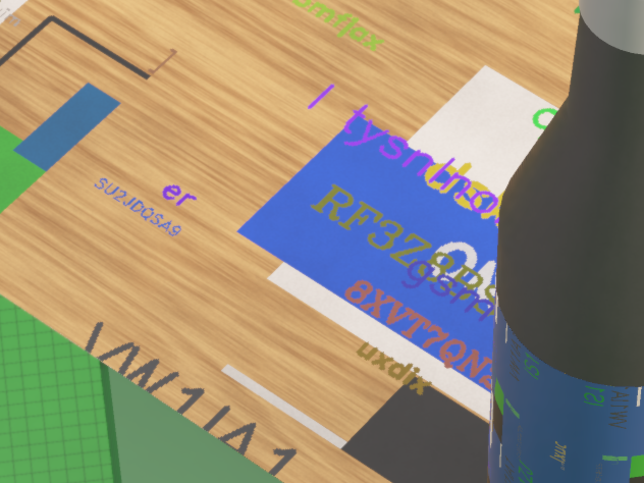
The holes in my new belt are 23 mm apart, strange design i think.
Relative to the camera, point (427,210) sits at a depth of 1013 mm.
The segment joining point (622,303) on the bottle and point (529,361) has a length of 39 mm.
